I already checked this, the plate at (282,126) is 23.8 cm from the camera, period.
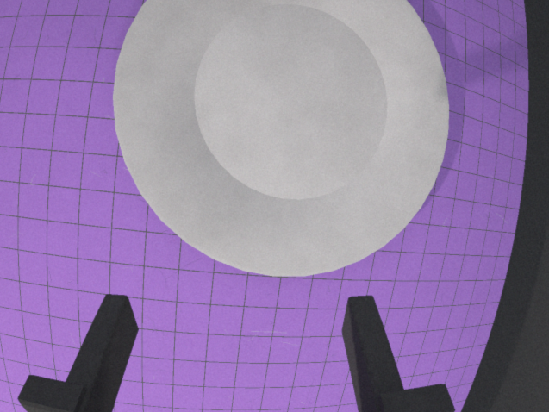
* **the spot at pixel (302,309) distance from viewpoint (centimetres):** 26.3
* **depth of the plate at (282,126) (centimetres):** 23.8
